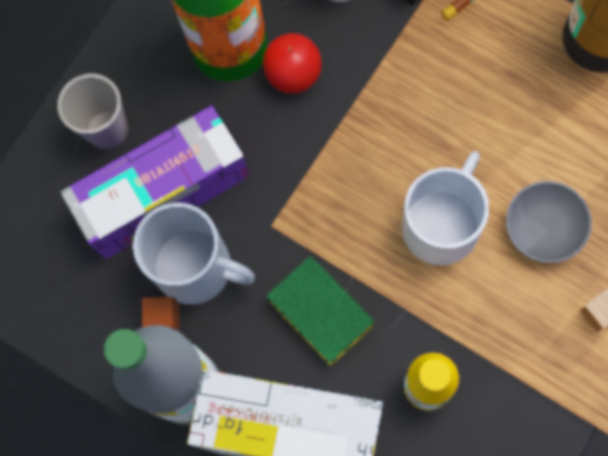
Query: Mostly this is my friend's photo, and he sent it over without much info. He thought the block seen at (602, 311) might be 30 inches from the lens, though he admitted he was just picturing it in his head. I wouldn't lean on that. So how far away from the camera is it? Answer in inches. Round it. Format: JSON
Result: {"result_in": 40}
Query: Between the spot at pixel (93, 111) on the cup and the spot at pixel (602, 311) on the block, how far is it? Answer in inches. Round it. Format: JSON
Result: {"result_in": 24}
